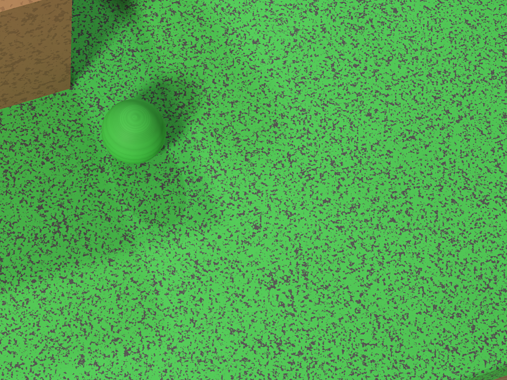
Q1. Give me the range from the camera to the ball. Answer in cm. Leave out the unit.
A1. 97.6

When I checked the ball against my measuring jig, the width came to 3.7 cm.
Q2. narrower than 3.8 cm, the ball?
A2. yes

